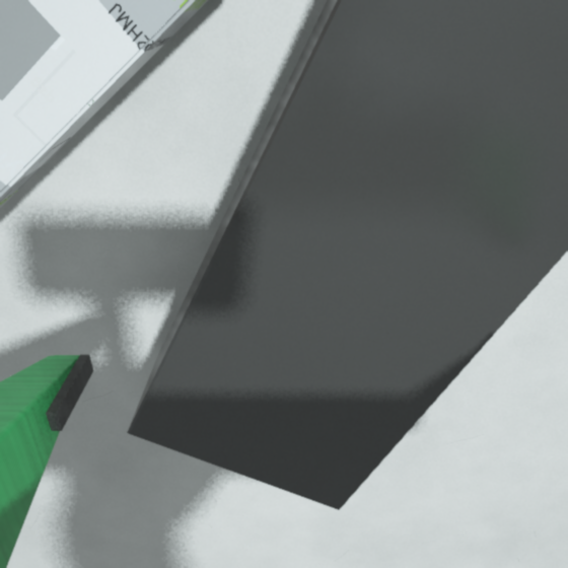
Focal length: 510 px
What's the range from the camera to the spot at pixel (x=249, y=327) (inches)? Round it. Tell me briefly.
Around 6 inches.

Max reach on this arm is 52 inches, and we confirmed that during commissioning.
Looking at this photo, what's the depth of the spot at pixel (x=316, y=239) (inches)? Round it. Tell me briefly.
Roughly 5 inches.

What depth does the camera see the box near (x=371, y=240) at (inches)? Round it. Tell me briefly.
About 5 inches.

